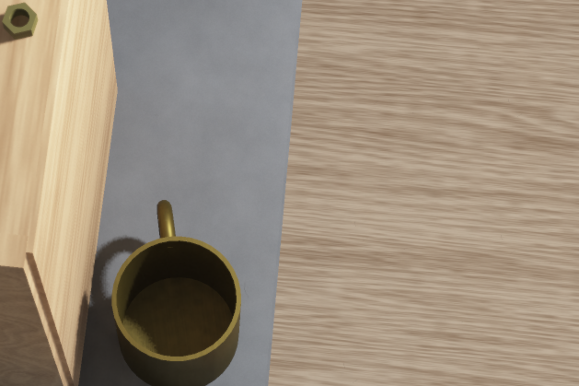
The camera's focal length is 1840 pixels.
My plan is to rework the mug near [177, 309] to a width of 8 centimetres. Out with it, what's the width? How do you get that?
Depth ≈ 118.8 cm
Endpoints: (119, 270), (237, 339)
Apparent size = √((237 - 119)² + (339 - 270)²) = 137 px
Actual size = depth · apparent size / focal length = 118.8 · 137 / 1840 = 8.8 cm
